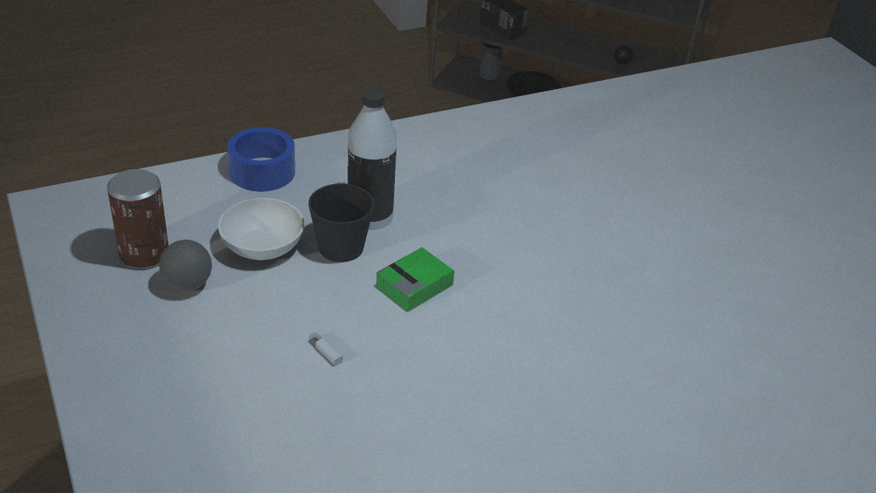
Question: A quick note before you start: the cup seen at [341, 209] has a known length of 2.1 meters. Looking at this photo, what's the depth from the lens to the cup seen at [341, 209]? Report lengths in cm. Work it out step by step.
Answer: 2.1 meters can't be right, so I'll go by the picture.
Actual span ≈ 10.9 cm
Edge pixels: (341, 183), (341, 261)
Span in pixels = 261 - 183 = 78 px
Focal length ≈ 1020 px
Depth = focal length × actual span / span in pixels = 1020 × 10.9 / 78 = 142.5 cm
